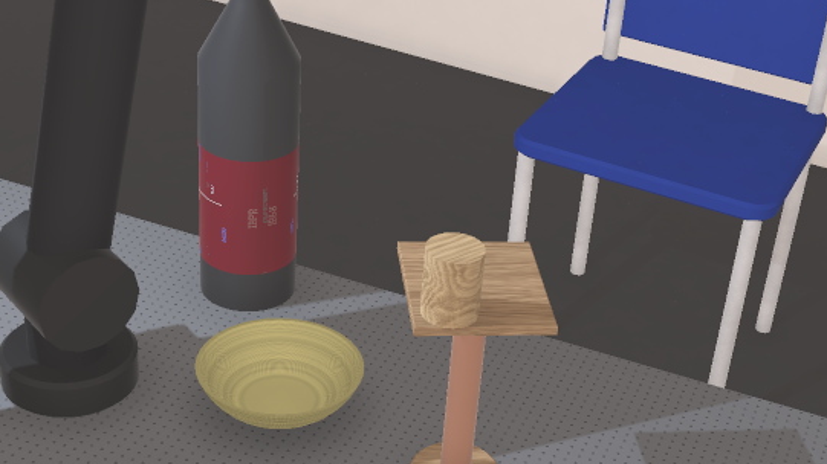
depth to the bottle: 124.9 cm
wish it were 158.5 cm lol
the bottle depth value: 124.9 cm
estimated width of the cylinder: 3.9 cm
